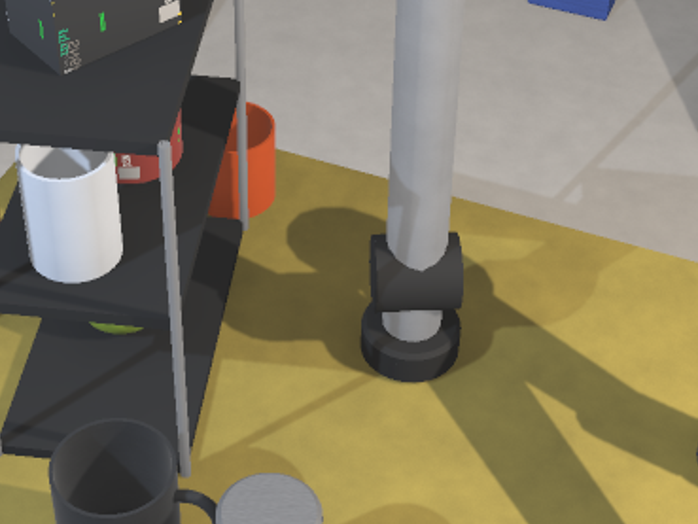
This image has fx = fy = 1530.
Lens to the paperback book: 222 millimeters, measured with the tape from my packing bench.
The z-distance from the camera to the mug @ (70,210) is 1070 millimeters.
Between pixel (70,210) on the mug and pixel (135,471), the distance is 211 millimeters.
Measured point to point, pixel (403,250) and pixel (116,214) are 239 millimeters apart.
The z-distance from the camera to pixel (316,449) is 1233 millimeters.
